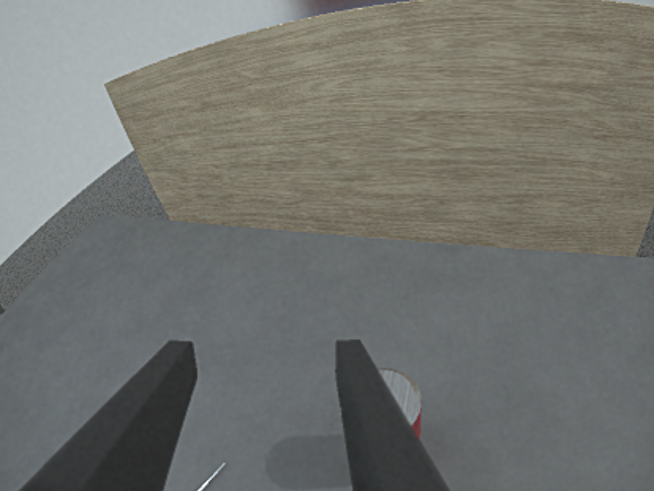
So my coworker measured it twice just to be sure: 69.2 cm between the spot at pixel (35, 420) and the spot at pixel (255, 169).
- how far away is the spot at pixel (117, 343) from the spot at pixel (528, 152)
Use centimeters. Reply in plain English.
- 75 cm
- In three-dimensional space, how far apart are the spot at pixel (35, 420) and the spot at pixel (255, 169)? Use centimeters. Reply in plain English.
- Straight line: 69.2 cm.
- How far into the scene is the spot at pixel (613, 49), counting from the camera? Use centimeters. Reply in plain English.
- 37.6 cm.
